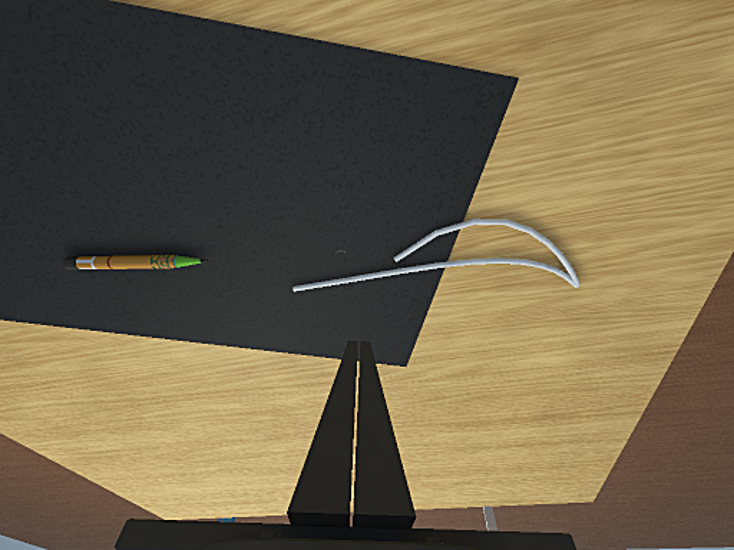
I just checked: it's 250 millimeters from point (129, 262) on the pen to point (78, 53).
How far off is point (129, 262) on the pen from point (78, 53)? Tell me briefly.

250 millimeters

